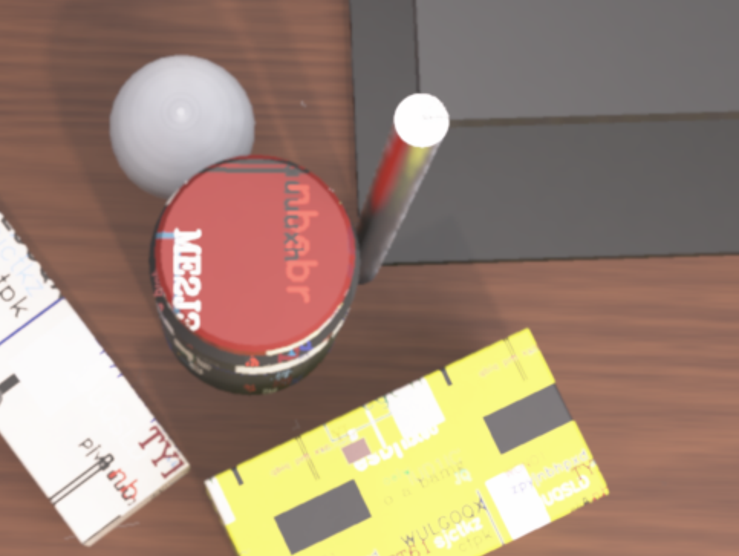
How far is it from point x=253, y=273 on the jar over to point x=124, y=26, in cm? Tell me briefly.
Approximately 18.6 centimeters.
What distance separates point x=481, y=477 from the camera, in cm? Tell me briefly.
71 centimeters.
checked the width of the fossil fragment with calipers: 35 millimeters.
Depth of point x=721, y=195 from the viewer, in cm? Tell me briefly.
Roughly 81 centimeters.
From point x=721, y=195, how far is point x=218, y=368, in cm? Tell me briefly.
They're about 22.9 centimeters apart.
